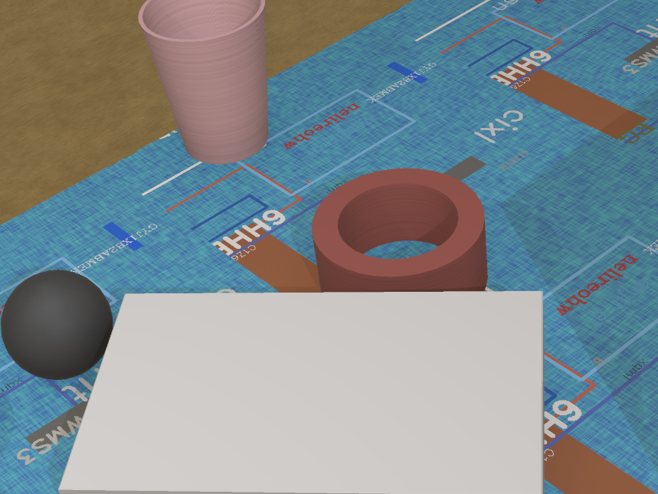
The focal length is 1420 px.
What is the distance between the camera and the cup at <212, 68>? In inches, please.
About 38.4 inches.
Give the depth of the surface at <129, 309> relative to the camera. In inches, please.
About 33.2 inches.
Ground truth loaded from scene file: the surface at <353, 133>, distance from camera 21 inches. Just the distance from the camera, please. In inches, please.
21 inches.
